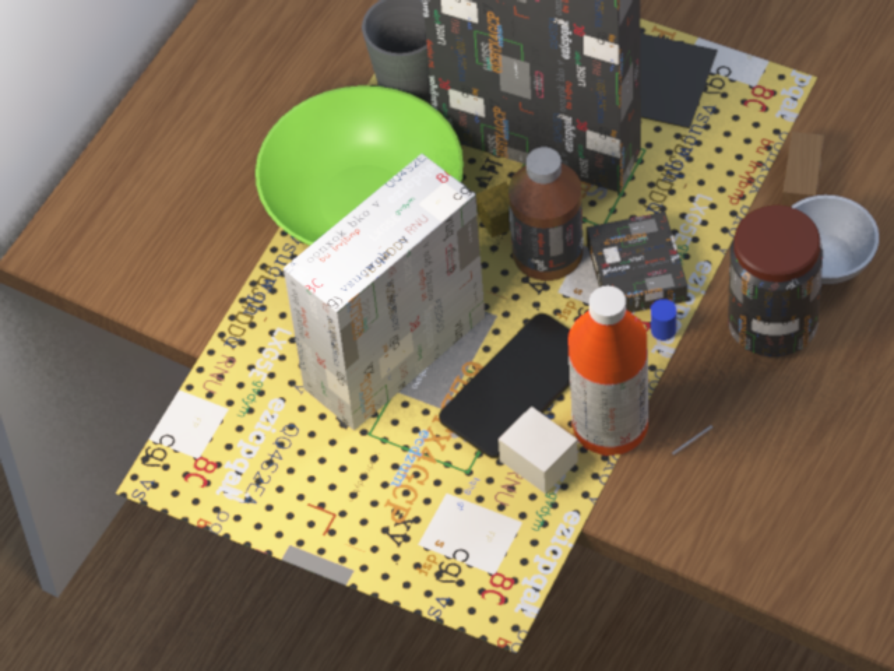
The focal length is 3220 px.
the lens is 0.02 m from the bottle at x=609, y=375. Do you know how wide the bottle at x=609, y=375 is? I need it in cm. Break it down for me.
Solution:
0.02 m can't be right, so I'll go by the picture.
Depth ≈ 273.2 cm
Edges: (570, 371), (647, 371)
Apparent size = 647 - 570 = 77 px
True size = depth * apparent size / focal length = 273.2 * 77 / 3220 = 6.5 cm
